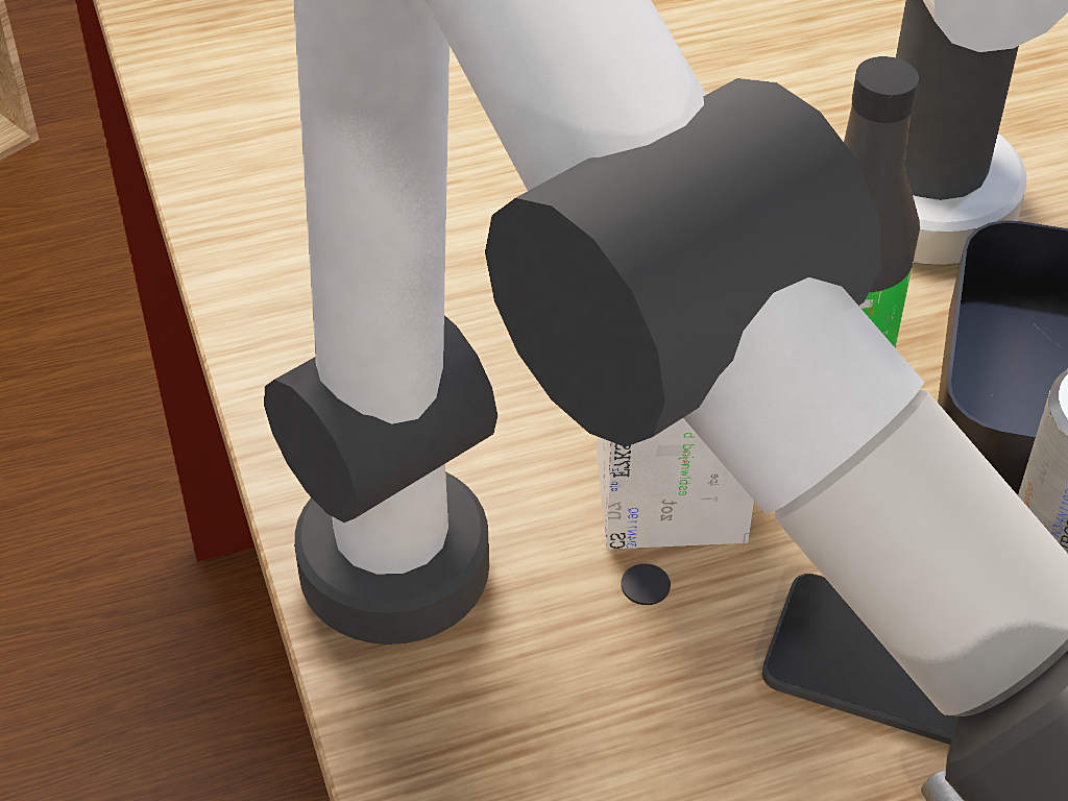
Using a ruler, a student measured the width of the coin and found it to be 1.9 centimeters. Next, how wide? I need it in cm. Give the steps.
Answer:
Actual span = 1.9 cm (as stated)
So the width is 1.9 cm.
